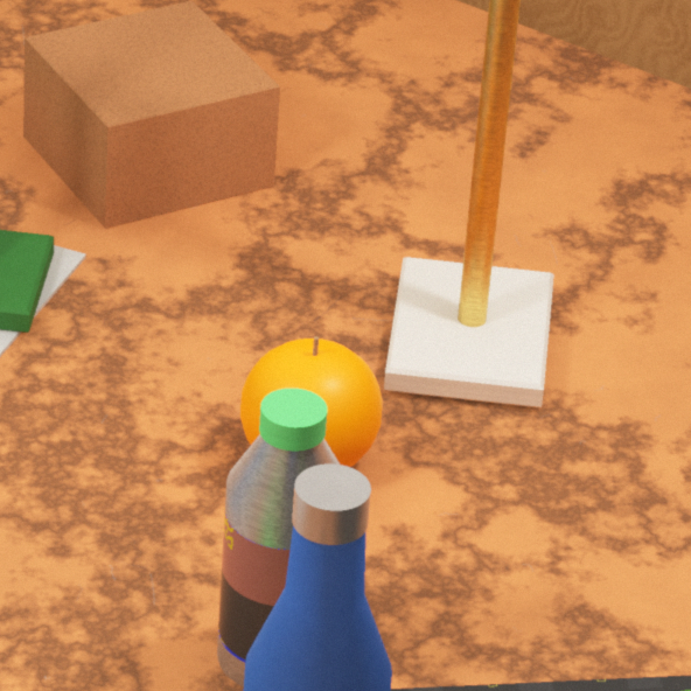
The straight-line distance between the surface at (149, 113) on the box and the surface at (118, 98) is 0.02 m.
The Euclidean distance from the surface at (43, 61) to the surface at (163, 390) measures 0.24 m.
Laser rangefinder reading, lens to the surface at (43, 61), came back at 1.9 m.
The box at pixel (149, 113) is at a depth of 1.86 m.
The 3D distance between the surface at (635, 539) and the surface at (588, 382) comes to 0.13 m.
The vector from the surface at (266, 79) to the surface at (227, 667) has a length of 0.44 m.
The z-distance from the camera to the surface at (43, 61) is 1.9 m.
